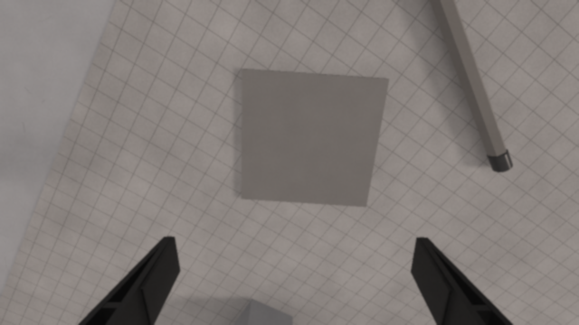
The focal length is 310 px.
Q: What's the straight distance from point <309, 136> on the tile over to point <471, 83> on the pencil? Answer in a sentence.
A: A straight line from point <309, 136> on the tile to point <471, 83> on the pencil would be 8 centimetres long.
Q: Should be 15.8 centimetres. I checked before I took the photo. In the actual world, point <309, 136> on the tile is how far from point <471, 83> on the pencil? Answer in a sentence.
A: The straight-line distance between point <309, 136> on the tile and point <471, 83> on the pencil is 15.8 centimetres.
